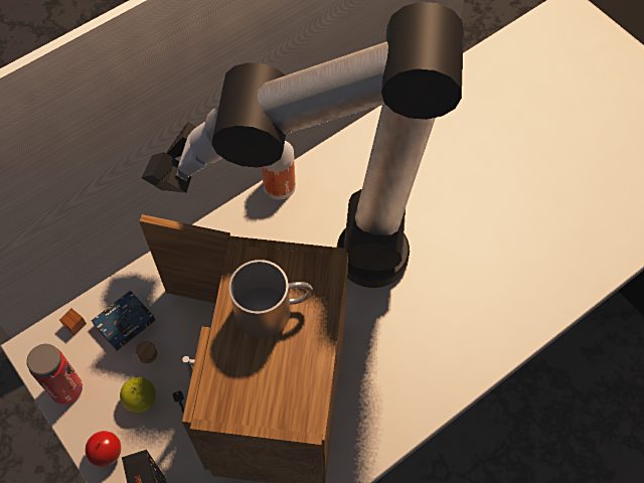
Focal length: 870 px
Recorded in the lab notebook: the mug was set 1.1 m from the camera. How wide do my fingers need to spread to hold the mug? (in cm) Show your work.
Depth ≈ 110.0 cm (from the question)
Opposite edges: (235, 272), (289, 318)
Span in the image = √((289 - 235)² + (318 - 272)²) = 71 px
Physical span = depth × span in the image / focal length = 110.0 × 71 / 870 = 9.0 cm
